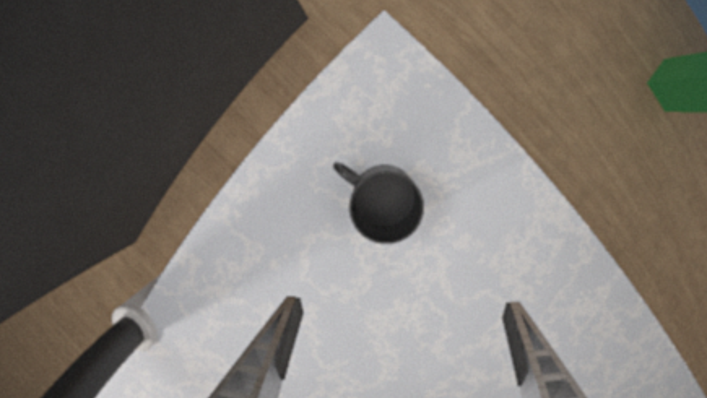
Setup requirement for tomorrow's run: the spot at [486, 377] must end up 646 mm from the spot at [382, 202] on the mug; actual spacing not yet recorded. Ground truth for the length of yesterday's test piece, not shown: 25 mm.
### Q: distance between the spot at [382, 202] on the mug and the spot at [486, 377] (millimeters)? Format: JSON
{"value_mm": 357}

